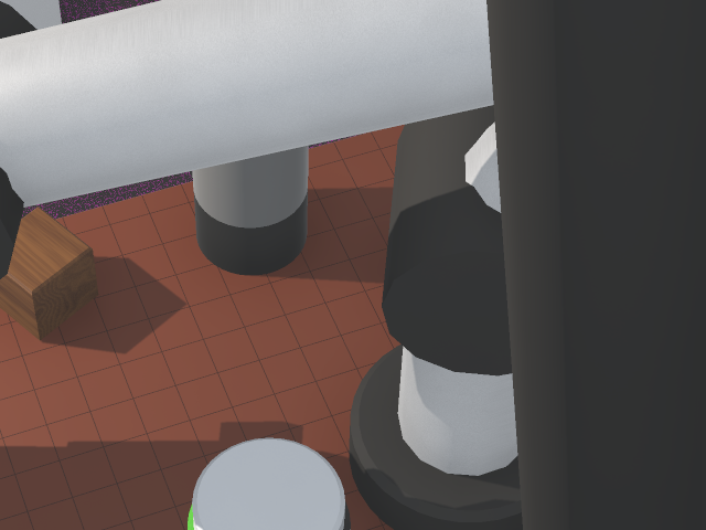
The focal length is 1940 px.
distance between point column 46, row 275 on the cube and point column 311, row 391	14.6 cm.
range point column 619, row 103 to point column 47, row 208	179.2 cm.
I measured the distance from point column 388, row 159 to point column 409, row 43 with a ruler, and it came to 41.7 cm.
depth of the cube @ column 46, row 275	100.9 cm.
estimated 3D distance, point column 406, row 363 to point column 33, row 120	25.6 cm.
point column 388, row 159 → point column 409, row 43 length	41.7 cm.
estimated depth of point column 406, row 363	91.8 cm.
